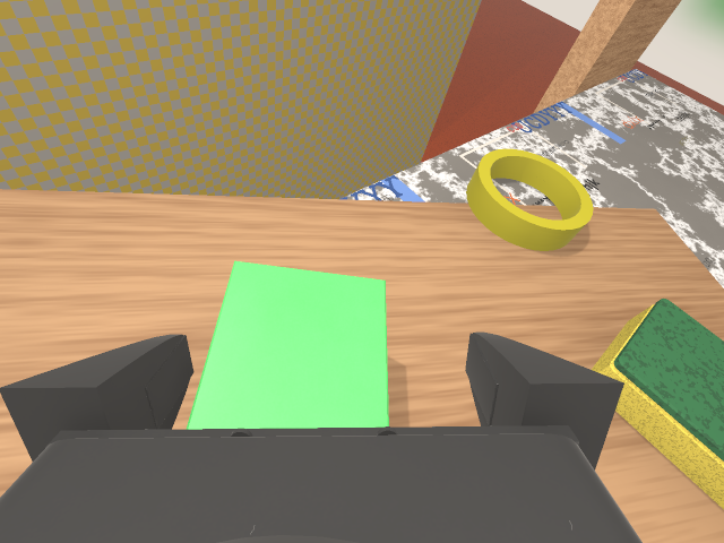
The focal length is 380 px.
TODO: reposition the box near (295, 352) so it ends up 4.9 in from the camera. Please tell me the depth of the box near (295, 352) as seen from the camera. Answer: 5.5 in
